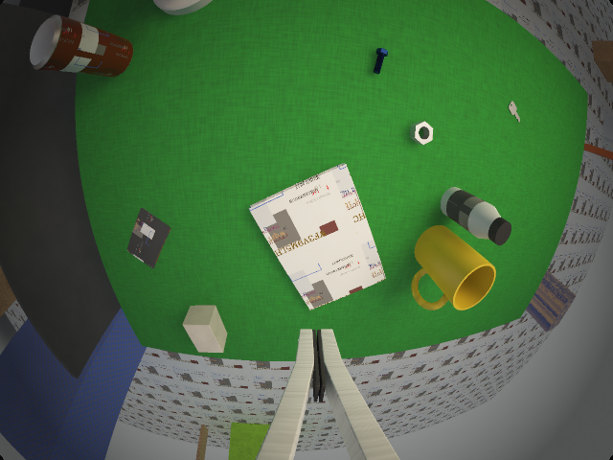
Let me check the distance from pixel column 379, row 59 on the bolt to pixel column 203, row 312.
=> around 41.6 centimetres
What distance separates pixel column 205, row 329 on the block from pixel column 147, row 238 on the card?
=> around 15.7 centimetres
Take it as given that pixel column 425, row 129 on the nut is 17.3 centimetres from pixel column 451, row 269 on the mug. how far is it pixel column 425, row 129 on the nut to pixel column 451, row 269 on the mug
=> 17.3 centimetres
